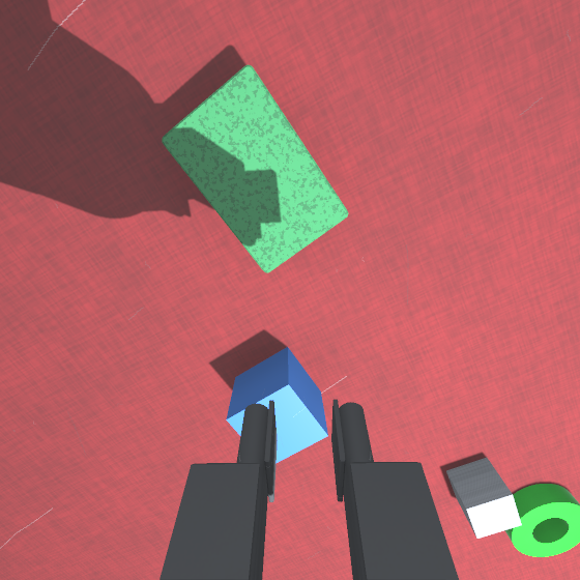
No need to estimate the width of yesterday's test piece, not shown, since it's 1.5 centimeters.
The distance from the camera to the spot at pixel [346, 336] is 27 centimeters.
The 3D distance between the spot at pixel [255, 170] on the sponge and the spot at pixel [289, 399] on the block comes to 14 centimeters.
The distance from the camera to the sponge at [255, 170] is 19 centimeters.
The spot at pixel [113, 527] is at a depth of 33 centimeters.
